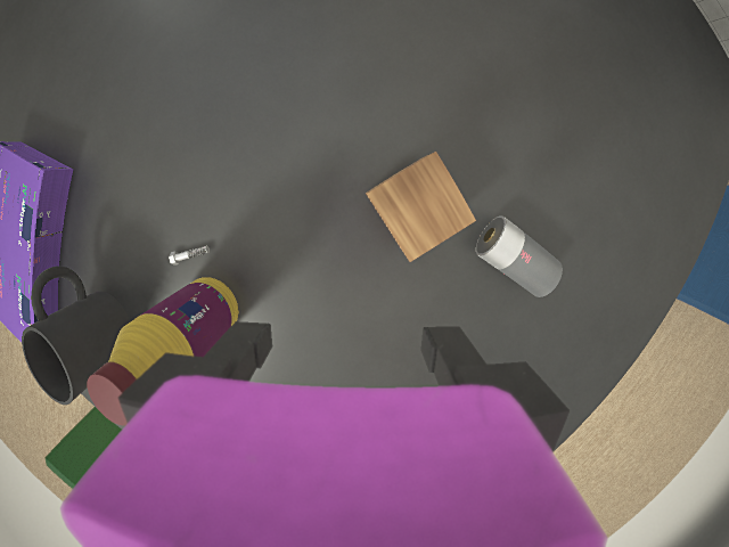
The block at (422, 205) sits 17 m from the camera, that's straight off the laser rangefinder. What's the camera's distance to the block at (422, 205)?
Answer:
I think there's been a mix-up: it looks like 17.4 cm, not 17 m.
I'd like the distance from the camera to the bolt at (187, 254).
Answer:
21.9 cm
